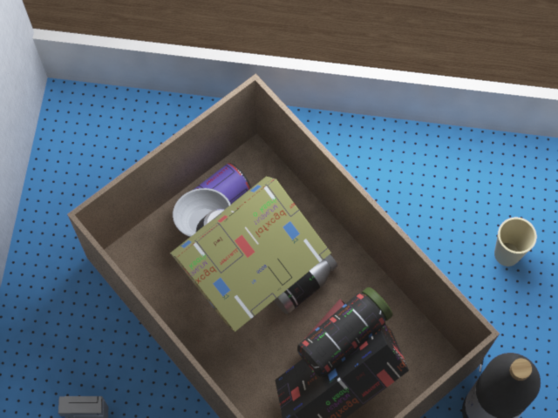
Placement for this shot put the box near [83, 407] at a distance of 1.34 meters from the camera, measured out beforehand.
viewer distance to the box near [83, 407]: 1.34 meters
